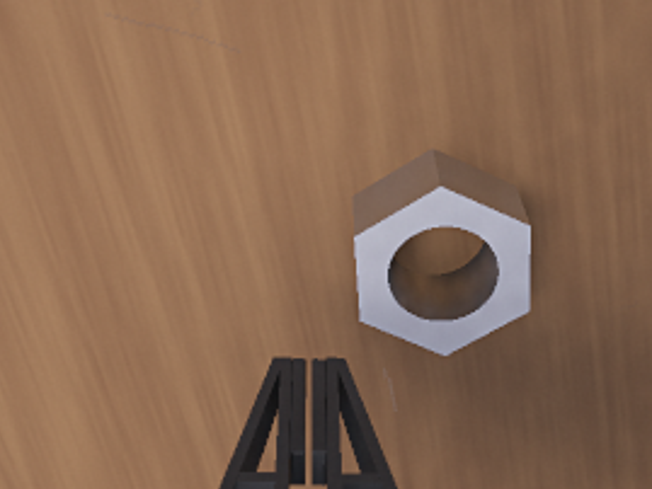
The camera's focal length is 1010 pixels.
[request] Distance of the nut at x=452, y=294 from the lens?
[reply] Around 20.1 centimetres.
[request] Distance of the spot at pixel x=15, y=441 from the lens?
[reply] Around 23.1 centimetres.
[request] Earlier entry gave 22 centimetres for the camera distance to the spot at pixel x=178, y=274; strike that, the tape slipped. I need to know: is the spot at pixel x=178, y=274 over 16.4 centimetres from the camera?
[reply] Yes.
